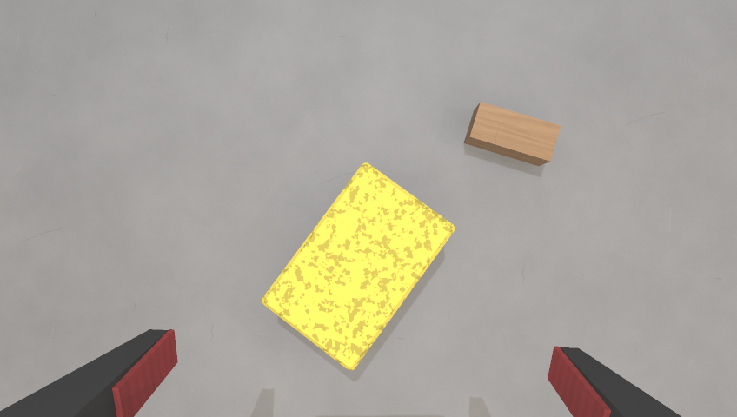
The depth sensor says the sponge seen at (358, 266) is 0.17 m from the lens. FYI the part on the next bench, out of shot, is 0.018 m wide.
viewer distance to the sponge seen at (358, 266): 0.17 m
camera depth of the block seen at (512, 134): 0.19 m
